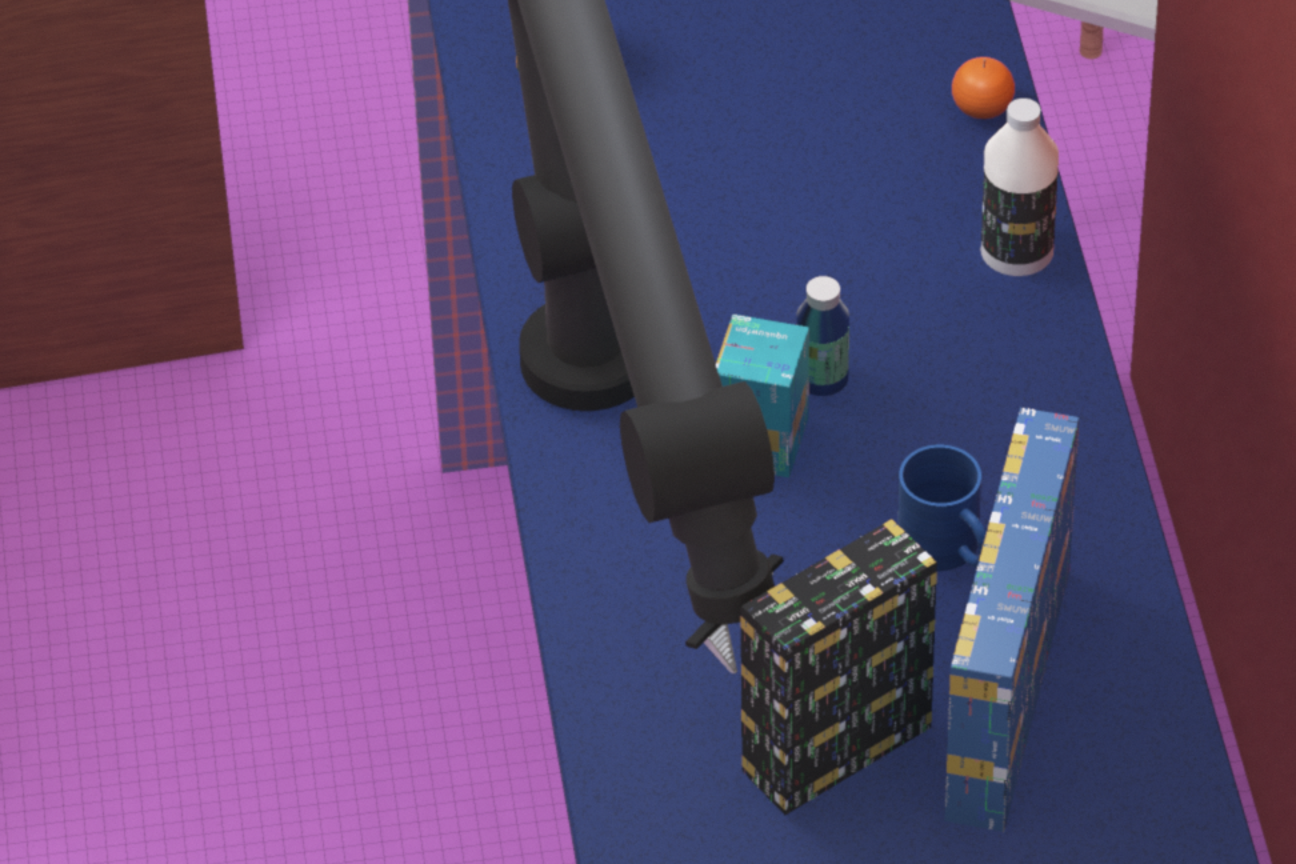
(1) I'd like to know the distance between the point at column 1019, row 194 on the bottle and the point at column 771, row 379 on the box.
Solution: Estimated: 1.1 feet.
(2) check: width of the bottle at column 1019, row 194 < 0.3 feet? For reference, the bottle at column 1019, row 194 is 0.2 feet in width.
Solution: Yes.
